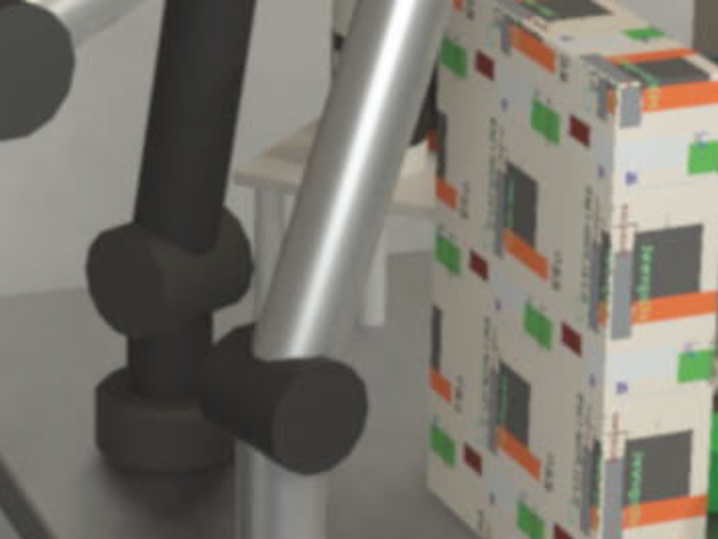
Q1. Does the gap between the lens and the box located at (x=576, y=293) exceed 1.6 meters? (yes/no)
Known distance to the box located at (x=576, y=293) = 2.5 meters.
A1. Yes.

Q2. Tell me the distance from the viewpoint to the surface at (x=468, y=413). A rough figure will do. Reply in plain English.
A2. Seen from the camera, the surface at (x=468, y=413) lies at a depth of 2.7 meters.

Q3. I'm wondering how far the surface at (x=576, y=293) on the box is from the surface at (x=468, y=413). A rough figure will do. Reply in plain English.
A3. The surface at (x=576, y=293) on the box and the surface at (x=468, y=413) are 0.2 meters apart.

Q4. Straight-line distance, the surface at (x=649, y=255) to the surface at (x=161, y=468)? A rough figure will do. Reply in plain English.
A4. Straight-line distance, the surface at (x=649, y=255) to the surface at (x=161, y=468): 0.4 meters.

